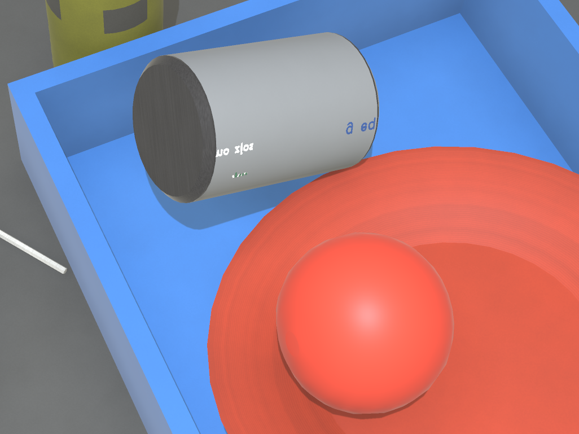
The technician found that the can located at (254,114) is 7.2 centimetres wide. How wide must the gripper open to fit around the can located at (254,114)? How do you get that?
True span = 7.2 cm (your figure)
There's nothing to calculate: the width is 7.2 cm.
